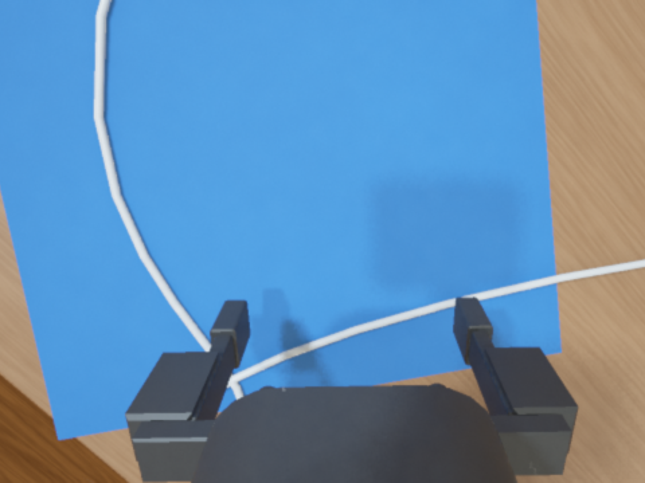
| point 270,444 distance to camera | 77mm |
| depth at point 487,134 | 186mm |
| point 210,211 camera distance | 185mm |
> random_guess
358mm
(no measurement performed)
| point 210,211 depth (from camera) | 185mm |
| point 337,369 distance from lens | 195mm |
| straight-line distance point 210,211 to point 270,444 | 122mm |
